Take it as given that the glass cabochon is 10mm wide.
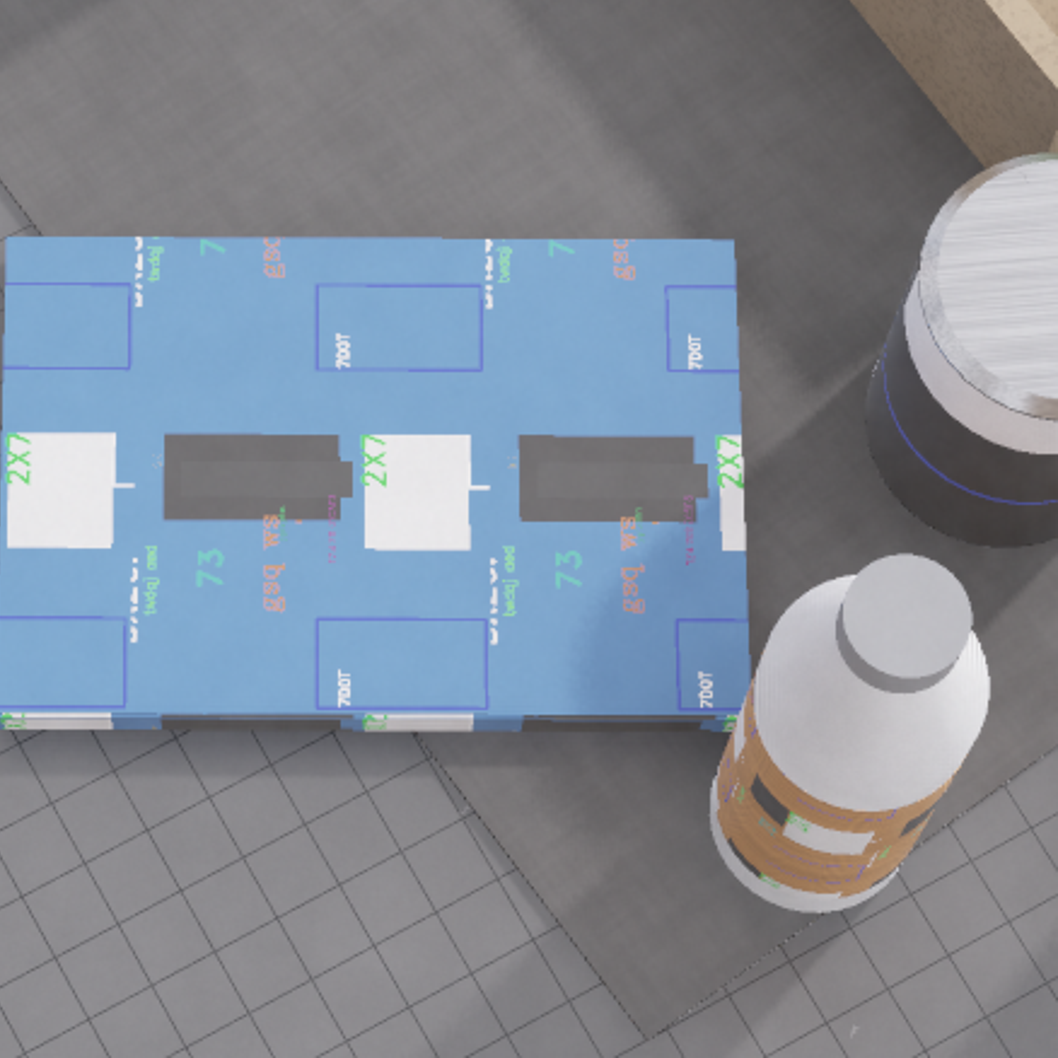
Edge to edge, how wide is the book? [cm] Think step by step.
Depth ≈ 116.8 cm
Edges: (372, 730), (375, 240)
Size in the image = √((375 − 372)² + (730 − 240)²) = 490 px
Focal length ≈ 4240 px
Actual size = depth × size in the image ÷ focal length = 116.8 × 490 ÷ 4240 = 13.5 cm
